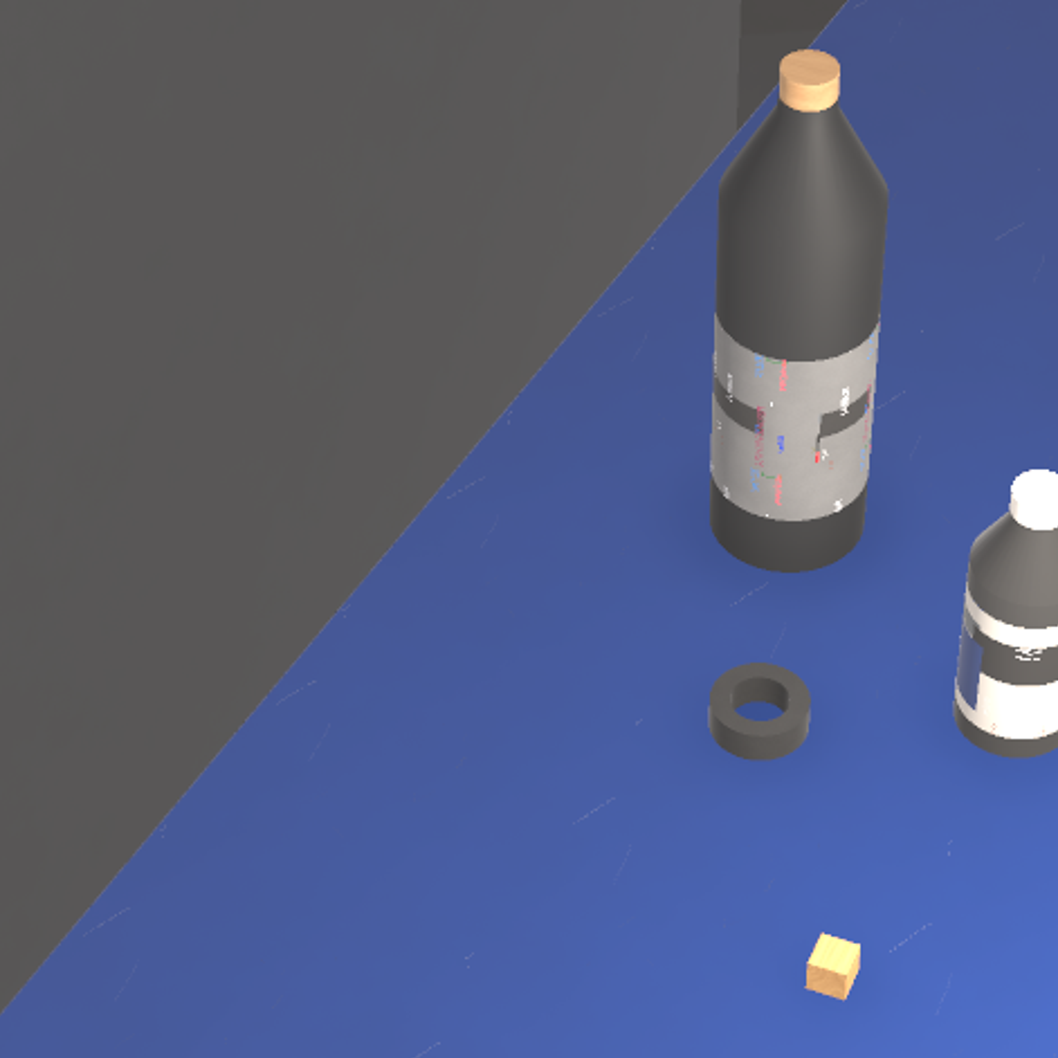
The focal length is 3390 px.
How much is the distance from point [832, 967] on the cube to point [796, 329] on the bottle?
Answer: About 0.34 meters.
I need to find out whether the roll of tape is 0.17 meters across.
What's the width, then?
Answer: About 0.05 meters.
